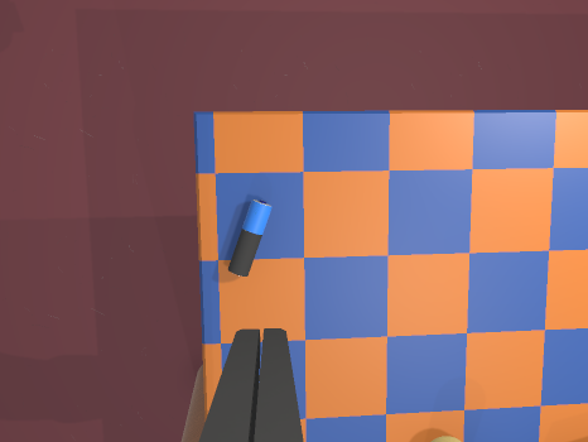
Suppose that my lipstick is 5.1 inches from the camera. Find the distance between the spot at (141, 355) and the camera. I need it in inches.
~40 inches
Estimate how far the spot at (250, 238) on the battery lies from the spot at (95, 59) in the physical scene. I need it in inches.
~29.2 inches
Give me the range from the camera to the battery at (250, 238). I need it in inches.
~13.7 inches
